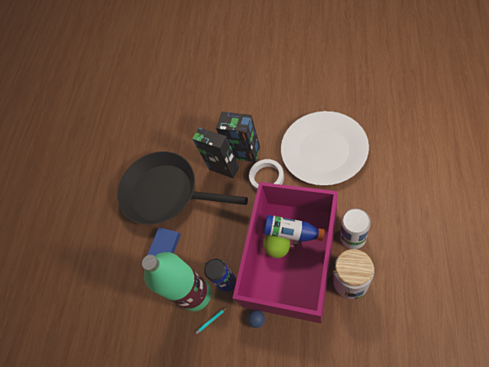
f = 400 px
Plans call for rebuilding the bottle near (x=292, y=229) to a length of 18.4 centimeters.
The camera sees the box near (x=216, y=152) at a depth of 107.4 centimeters.
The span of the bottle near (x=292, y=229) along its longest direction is 14.5 centimeters.
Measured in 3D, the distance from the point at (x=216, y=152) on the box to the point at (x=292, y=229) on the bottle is 29.1 centimeters.
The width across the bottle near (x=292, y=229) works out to 4.5 centimeters.
